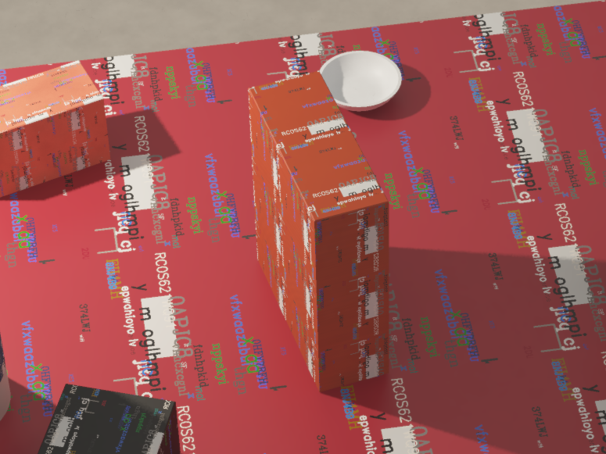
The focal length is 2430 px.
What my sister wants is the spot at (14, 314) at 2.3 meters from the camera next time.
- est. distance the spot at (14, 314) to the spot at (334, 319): 0.31 meters
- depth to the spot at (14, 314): 2.12 meters
